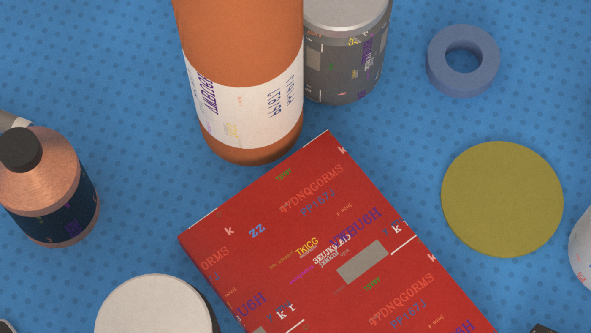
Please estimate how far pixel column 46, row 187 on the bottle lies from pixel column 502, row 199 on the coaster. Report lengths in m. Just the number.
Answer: 0.364
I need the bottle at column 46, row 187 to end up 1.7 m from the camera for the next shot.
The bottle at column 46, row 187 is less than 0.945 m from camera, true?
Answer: yep
